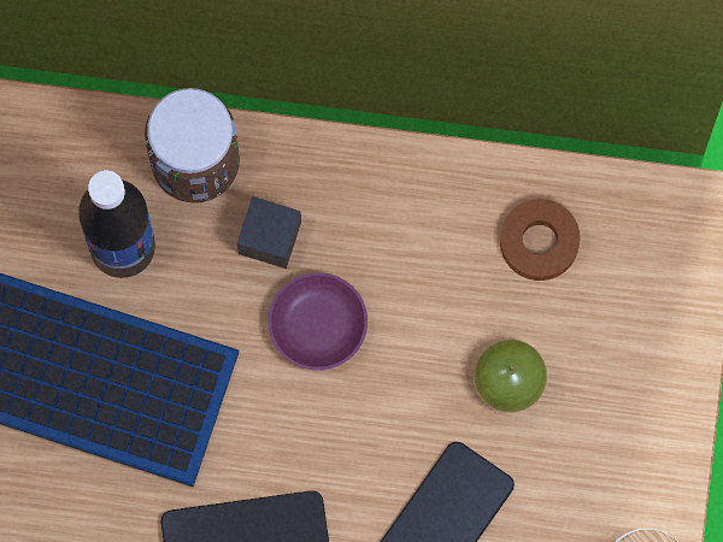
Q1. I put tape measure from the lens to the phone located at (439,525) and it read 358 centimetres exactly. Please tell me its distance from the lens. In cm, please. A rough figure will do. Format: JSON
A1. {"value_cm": 358}

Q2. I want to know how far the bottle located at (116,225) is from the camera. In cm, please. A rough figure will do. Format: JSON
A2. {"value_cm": 348}

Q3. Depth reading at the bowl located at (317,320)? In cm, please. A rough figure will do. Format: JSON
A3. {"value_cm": 362}

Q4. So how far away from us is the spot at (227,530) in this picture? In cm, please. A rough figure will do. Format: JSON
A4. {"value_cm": 358}

